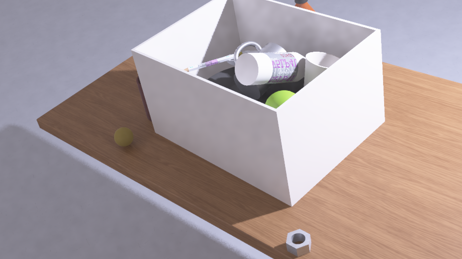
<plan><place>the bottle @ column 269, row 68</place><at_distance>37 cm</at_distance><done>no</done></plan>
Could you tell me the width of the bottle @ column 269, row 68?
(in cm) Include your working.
Distance from the camera: about 121.9 cm
Opposite edges: (269, 53), (270, 83)
Size in the image = sqrt((270 - 269)^2 + (83 - 53)^2) = 30 px
Focal length: about 650 px
True size = distance from the camera * size in the image / focal length = 121.9 * 30 / 650 = 5.6 cm
